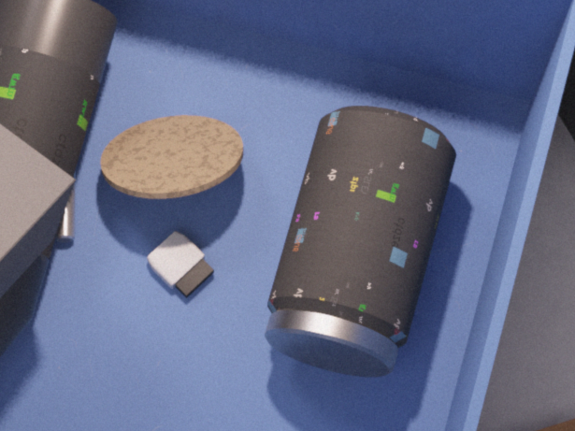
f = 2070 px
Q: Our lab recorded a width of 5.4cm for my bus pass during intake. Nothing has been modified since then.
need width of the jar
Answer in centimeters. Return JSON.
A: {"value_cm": 8.1}
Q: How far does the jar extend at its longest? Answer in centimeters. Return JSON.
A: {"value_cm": 15.4}
